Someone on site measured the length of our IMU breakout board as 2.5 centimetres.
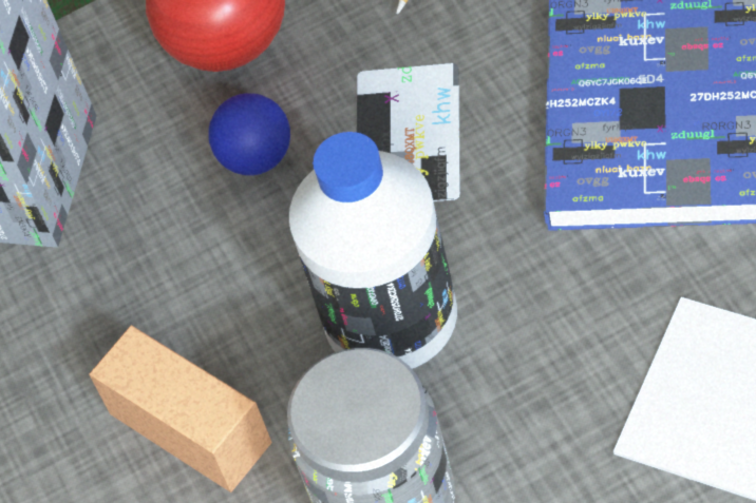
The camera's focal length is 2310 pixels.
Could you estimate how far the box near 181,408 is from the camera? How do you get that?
Actual span ≈ 8.9 cm
Edge pixels: (104, 357), (258, 457)
Apparent span = √((258 - 104)² + (457 - 357)²) = 184 px
Distance = focal length × actual span / apparent span = 2310 × 8.9 / 184 = 111.7 cm
